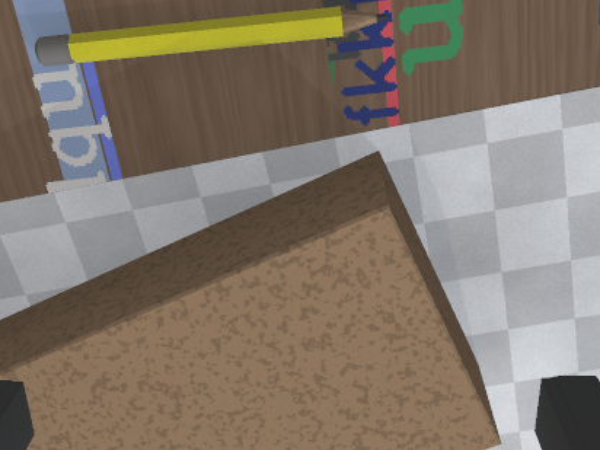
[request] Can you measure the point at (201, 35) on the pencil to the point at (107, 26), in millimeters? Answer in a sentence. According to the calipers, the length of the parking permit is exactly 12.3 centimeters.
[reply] A string stretched from the point at (201, 35) on the pencil to the point at (107, 26) would measure 28 mm.
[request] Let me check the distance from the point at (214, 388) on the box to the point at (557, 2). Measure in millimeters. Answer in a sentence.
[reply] The direct distance between the point at (214, 388) on the box and the point at (557, 2) works out to 139 mm.
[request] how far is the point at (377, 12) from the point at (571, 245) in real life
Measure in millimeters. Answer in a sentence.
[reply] The vector from the point at (571, 245) to the point at (377, 12) has a length of 92 mm.
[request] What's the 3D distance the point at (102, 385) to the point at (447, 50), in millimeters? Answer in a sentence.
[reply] Taking depth into account, the point at (102, 385) and the point at (447, 50) are 132 mm apart.
